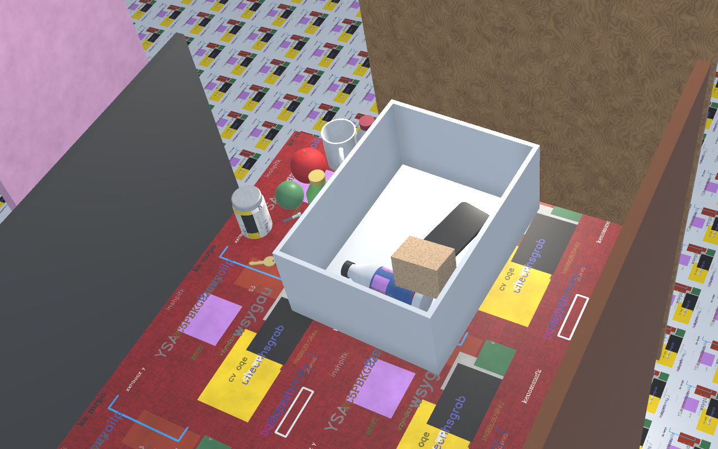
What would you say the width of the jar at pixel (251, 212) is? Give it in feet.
~0.2 feet.
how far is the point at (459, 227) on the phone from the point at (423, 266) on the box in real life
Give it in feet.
~0.7 feet.
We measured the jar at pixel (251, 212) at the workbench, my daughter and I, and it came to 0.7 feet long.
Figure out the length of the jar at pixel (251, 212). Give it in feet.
0.7 feet.
